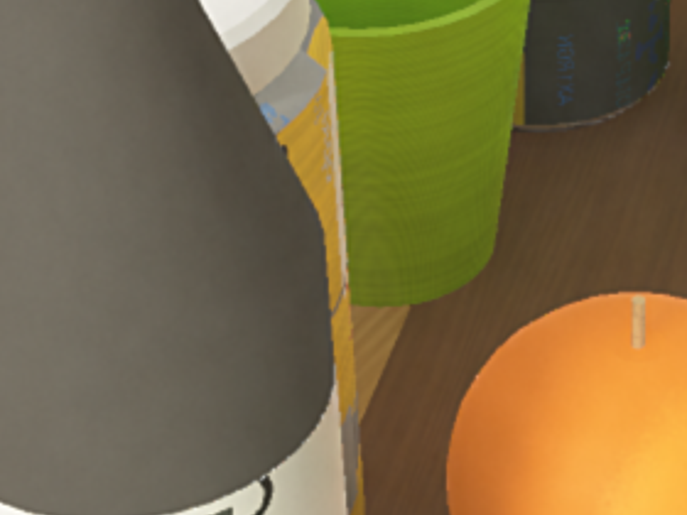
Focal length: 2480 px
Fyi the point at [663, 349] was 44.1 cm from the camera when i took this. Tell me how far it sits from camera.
44.1 cm.
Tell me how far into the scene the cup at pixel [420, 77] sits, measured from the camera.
Approx. 51.2 cm.
